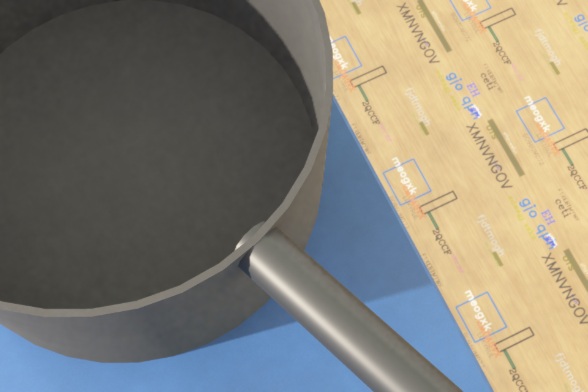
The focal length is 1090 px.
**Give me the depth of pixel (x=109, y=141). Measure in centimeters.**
Close to 54.4cm.

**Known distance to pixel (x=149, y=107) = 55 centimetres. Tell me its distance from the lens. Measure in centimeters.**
The camera is 55cm from pixel (x=149, y=107).

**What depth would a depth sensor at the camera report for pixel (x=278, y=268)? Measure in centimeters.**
The camera is 40.5cm from pixel (x=278, y=268).

